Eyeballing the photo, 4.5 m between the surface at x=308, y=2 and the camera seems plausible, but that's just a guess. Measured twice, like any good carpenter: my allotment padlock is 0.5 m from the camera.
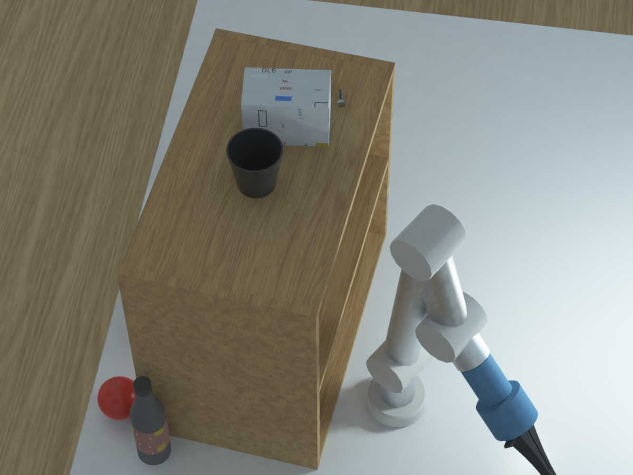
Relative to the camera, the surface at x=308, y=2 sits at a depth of 3.5 m.
